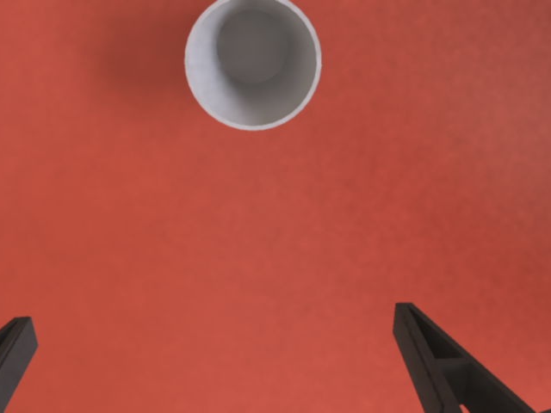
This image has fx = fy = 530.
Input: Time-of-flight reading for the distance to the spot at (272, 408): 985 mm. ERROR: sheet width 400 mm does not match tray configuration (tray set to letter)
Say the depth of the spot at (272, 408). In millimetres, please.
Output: 985 mm
